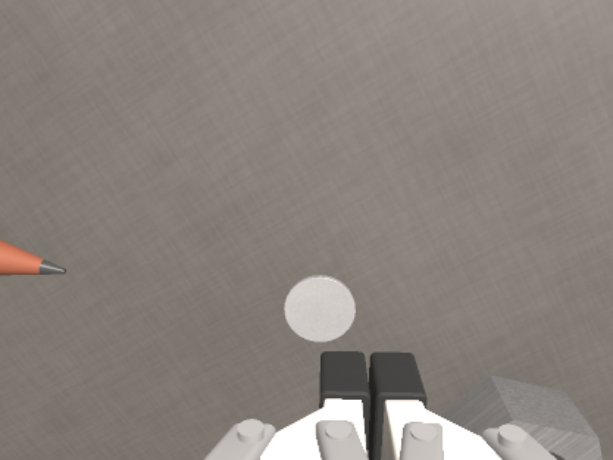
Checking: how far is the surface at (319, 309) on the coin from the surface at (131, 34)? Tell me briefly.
82 mm
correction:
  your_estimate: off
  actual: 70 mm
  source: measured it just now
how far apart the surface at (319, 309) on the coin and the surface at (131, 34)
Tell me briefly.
I get 70 mm.
